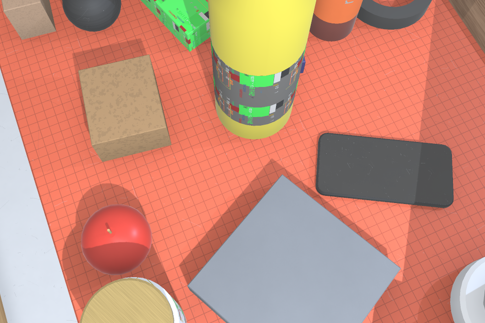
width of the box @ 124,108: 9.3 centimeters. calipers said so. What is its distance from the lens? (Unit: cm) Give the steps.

Real span ≈ 9.3 cm (given)
Edges: (86, 116), (160, 99)
Span in pixels = √((160 - 86)² + (116 - 99)²) = 76 px
Focal length ≈ 580 px
Distance = focal length × real span / span in pixels = 580 × 9.3 / 76 = 71.0 cm
